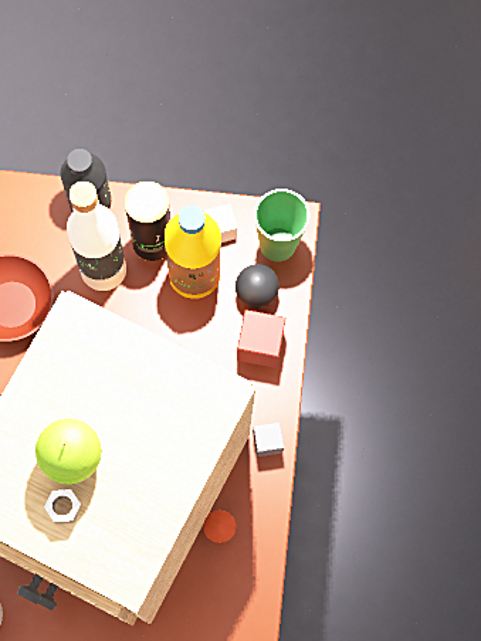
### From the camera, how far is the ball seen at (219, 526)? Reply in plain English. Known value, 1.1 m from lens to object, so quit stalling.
Depth: 1.1 m.

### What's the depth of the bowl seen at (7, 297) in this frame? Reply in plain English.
The camera is 1.202 m from the bowl seen at (7, 297).

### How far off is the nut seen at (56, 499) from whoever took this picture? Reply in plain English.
The camera is 0.931 m from the nut seen at (56, 499).

